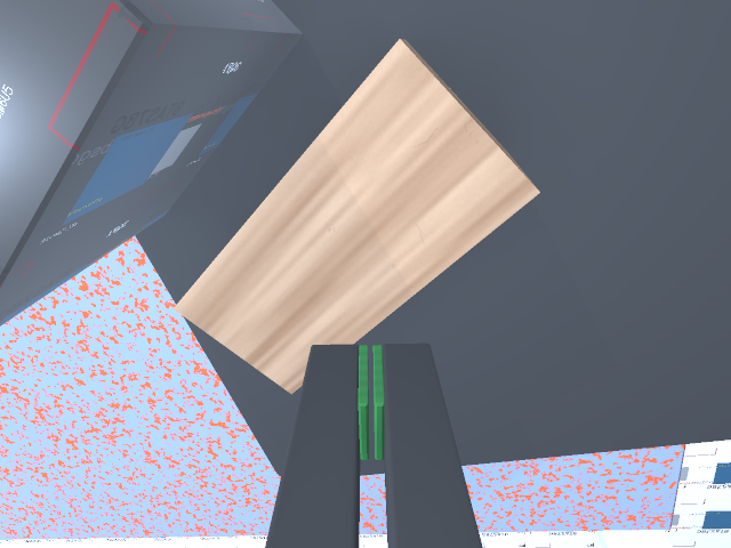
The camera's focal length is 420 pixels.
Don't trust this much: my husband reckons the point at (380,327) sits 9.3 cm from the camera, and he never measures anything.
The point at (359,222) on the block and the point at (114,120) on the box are 6.3 cm apart.
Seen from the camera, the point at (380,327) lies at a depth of 19.4 cm.
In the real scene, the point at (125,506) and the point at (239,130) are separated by 28.7 cm, point to point.
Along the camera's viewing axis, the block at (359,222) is 11.9 cm out.
